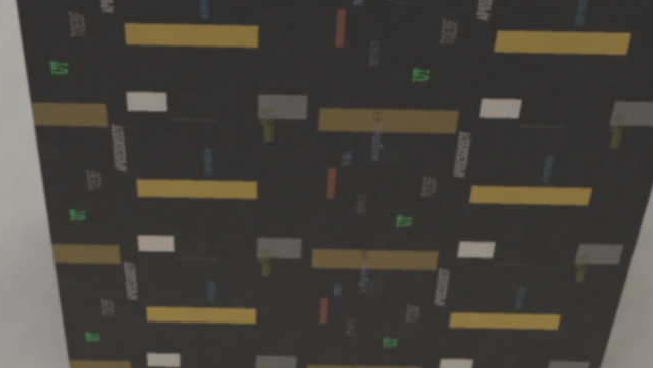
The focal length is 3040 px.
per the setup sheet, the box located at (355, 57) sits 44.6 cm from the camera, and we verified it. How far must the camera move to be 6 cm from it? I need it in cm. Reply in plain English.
It works out to 38.6 cm.
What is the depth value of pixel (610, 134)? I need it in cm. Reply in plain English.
46.9 cm from the camera.
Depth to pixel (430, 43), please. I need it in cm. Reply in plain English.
Depth: 44.2 cm.
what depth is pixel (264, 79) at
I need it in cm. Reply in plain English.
Depth: 45.3 cm.
